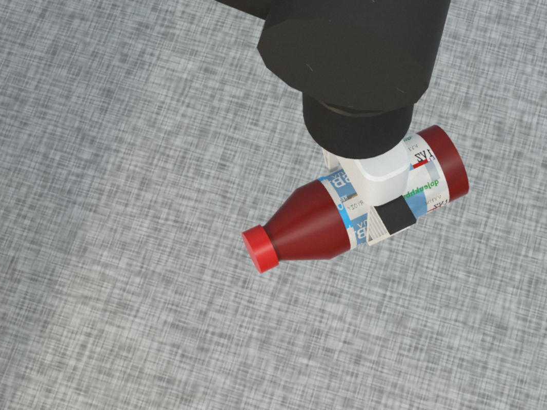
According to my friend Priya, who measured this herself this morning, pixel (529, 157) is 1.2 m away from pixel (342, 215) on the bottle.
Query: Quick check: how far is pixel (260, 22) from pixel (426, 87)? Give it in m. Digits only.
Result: 1.557
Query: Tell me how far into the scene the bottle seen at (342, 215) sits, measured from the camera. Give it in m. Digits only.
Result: 0.961
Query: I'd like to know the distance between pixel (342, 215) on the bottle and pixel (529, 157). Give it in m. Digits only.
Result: 1.2
